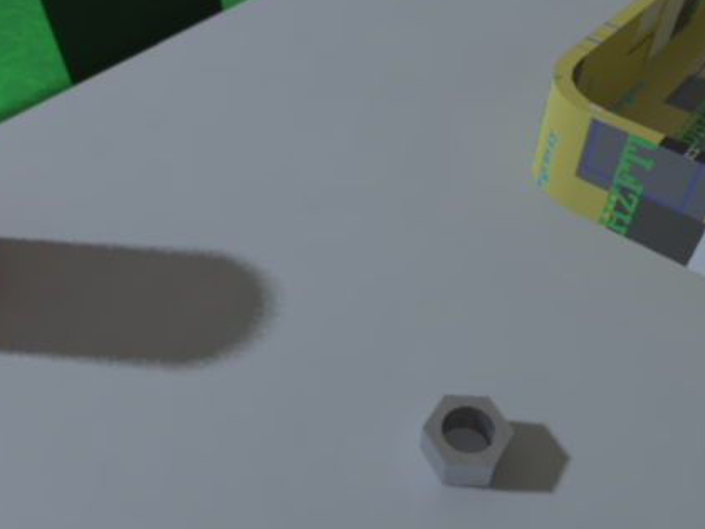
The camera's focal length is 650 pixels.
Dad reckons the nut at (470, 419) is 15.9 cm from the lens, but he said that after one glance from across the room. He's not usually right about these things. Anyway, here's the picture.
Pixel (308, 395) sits 14.3 cm from the camera.
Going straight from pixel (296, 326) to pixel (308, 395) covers 2 cm.
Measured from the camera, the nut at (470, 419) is 13.3 cm away.
